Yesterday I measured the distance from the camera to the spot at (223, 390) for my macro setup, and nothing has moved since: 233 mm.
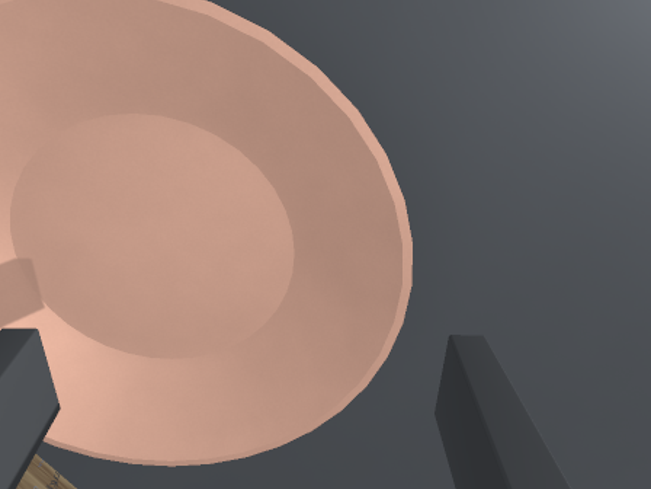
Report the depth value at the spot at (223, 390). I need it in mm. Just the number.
233
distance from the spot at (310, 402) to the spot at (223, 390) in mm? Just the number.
41
